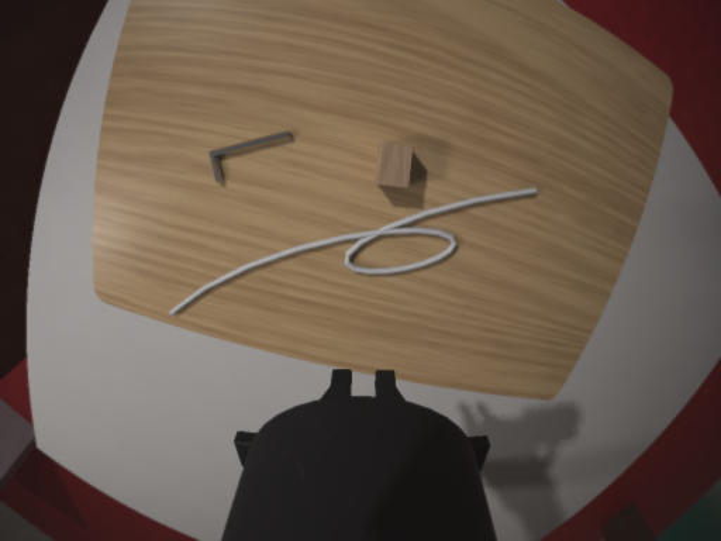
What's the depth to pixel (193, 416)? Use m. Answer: Approx. 0.383 m
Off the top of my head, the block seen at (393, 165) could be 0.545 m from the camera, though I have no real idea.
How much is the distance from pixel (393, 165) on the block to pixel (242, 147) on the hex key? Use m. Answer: Approx. 0.124 m
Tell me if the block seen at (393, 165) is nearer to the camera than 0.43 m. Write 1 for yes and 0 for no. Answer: 1
